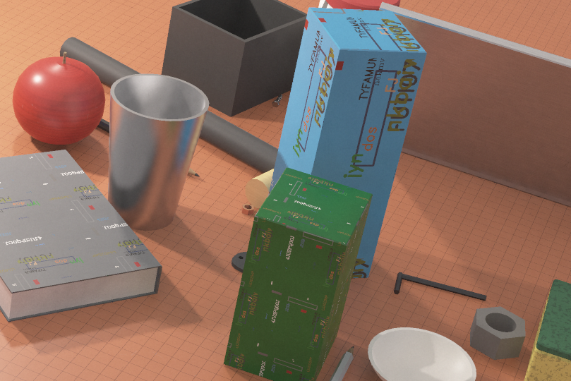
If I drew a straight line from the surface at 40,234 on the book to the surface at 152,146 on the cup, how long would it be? Roughly 0.109 metres.
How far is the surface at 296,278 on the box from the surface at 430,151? 0.397 metres or so.
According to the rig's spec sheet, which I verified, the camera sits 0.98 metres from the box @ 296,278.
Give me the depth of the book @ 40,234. Depth: 1.082 metres.
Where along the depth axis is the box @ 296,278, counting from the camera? 0.98 metres from the camera.
